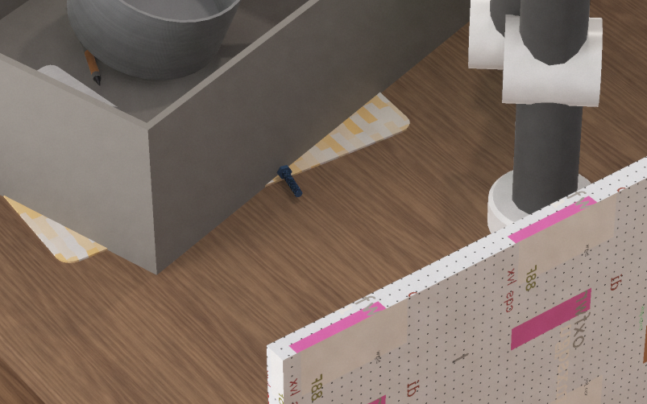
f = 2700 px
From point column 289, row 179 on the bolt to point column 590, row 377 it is 0.49 metres.
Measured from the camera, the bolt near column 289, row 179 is 2.59 metres away.
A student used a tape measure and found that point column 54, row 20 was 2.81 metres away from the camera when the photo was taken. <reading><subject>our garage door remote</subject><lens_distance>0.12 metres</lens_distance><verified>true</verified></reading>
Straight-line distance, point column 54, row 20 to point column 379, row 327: 0.93 metres.
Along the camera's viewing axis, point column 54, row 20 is 2.81 metres out.
